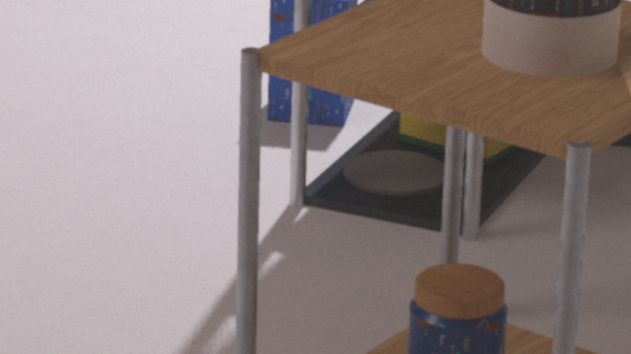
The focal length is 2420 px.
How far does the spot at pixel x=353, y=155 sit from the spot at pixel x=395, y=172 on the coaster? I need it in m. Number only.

0.06

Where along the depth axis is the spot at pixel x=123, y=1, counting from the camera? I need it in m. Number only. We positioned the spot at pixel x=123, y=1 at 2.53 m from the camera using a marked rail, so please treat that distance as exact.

2.53

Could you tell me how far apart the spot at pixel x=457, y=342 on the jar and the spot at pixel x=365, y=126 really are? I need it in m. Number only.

0.59

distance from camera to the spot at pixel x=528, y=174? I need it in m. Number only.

2.13

